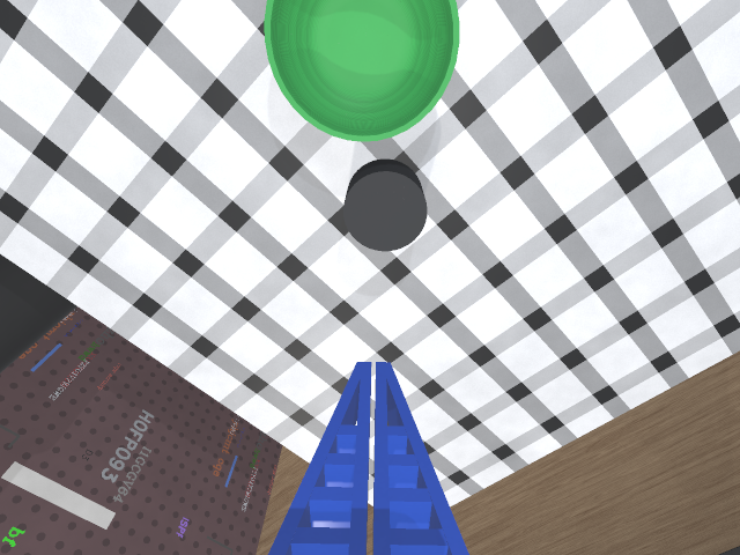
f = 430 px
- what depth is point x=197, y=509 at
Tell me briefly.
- In camera coordinates, point x=197, y=509 has a depth of 0.599 m.
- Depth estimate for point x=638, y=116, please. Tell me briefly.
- Measured from the camera, point x=638, y=116 is 0.247 m away.
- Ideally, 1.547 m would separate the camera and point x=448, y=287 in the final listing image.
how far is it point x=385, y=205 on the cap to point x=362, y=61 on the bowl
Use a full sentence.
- The Euclidean distance from point x=385, y=205 on the cap to point x=362, y=61 on the bowl measures 0.078 m.
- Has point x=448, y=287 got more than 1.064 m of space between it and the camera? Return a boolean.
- false
